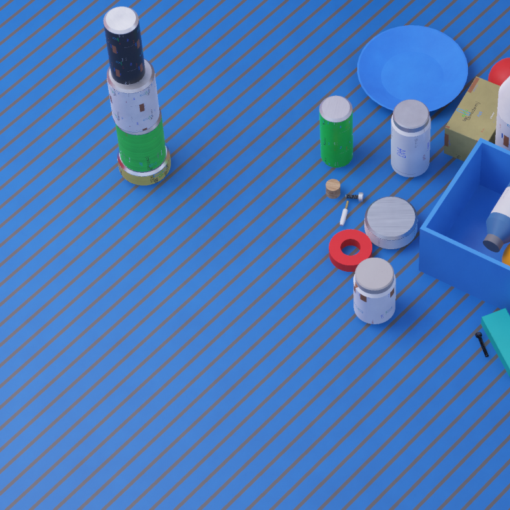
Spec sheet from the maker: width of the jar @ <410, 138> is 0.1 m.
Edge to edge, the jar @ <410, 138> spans 0.1 m.
